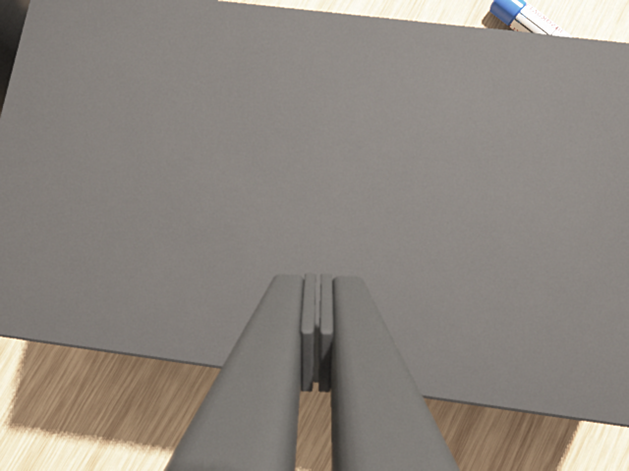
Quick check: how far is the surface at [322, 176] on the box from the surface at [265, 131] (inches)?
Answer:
0.8
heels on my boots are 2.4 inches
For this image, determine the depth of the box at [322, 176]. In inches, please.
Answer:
4.5
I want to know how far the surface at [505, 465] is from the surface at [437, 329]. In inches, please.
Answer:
4
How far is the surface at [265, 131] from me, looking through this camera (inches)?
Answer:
4.6
